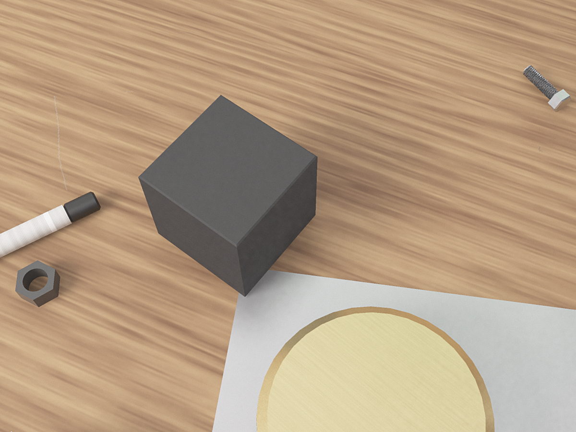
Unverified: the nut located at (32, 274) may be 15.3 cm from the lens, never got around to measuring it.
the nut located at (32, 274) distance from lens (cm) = 33.7
